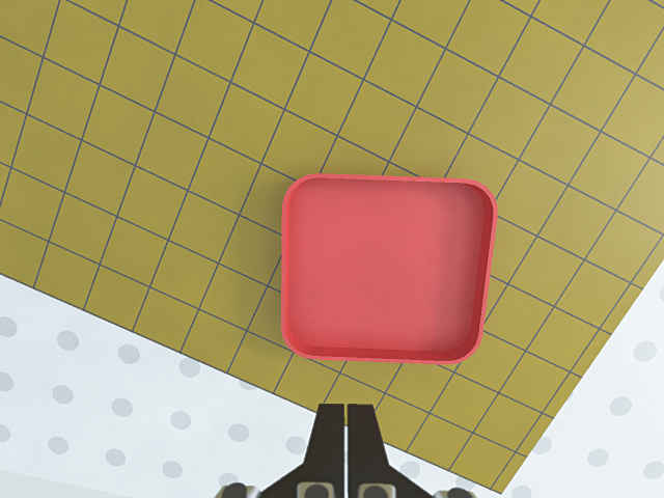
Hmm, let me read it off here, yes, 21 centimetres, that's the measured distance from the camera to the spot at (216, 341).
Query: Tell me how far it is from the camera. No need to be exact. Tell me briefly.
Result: The stated value is 21 centimetres.
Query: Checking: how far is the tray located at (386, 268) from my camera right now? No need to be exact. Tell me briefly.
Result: The camera is 20 centimetres from the tray located at (386, 268).
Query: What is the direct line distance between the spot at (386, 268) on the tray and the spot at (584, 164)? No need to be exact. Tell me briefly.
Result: It comes to 12 centimetres.
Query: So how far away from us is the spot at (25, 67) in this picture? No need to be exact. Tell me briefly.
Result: 18 centimetres from the camera.
